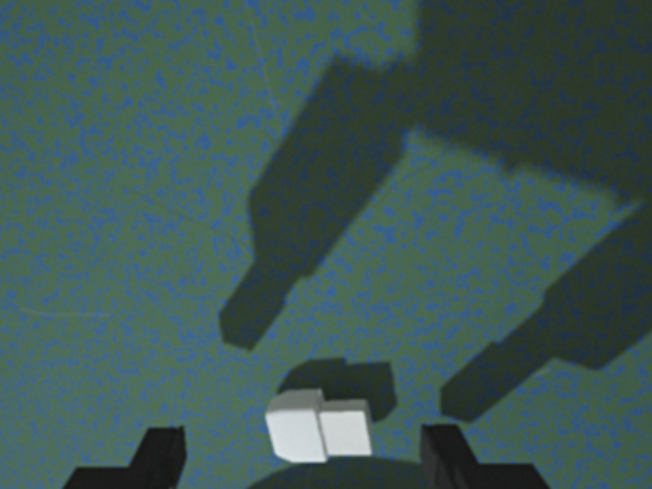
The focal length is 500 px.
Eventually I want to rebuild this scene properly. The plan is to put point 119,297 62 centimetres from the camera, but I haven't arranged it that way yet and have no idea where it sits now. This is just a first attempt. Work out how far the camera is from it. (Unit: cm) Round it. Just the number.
18

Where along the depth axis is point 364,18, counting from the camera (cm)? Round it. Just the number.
14

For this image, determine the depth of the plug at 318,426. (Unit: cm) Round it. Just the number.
17

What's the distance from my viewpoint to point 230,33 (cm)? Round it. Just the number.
15

